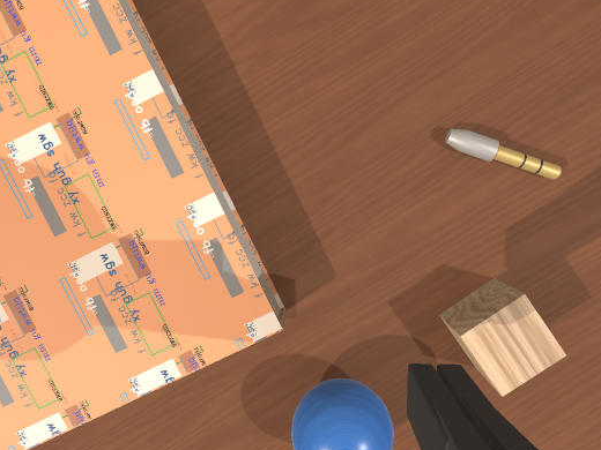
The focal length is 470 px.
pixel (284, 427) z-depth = 224 mm.
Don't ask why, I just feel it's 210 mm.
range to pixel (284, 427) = 224 mm.
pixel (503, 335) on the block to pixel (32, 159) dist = 198 mm.
